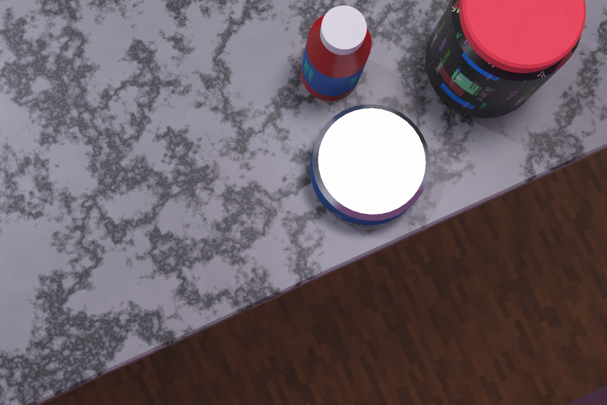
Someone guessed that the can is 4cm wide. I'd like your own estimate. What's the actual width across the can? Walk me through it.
Depth ~ 81.3 cm
Opposite edges: (316, 138), (422, 191)
Size in the image = sqrt((422 - 316)**2 + (191 - 138)**2) = 119 px
Focal length ~ 1140 px
Actual size = depth * size in the image / focal length = 81.3 * 119 / 1140 = 8.5 cm
